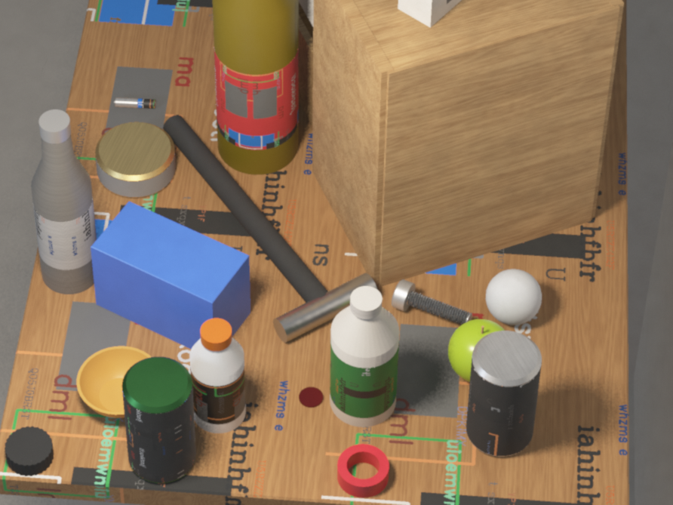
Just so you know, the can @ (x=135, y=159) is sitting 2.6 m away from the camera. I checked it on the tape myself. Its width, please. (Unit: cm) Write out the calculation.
Depth = 260.0 cm (from the question)
Endpoints: (96, 160), (175, 160)
Span in pixels = 175 − 96 = 79 px
Focal length ≈ 2450 px
Physical span = depth × span in pixels ÷ focal length = 260.0 × 79 ÷ 2450 = 8.4 cm
